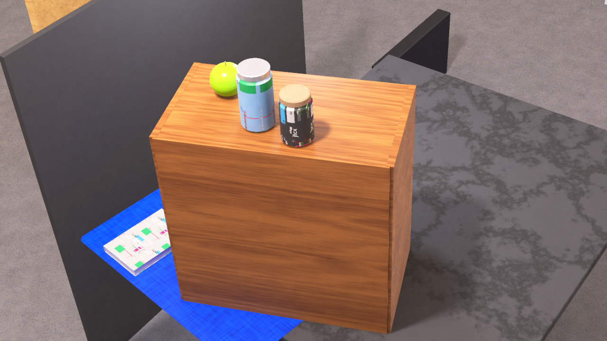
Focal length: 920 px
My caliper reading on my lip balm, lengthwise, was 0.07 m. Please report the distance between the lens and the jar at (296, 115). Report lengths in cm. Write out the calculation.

True size ≈ 12.4 cm
Edge pixels: (294, 84), (297, 146)
Size in pixels = √((297 - 294)² + (146 - 84)²) = 62 px
Distance = focal length × true size / size in pixels = 920 × 12.4 / 62 = 184.0 cm
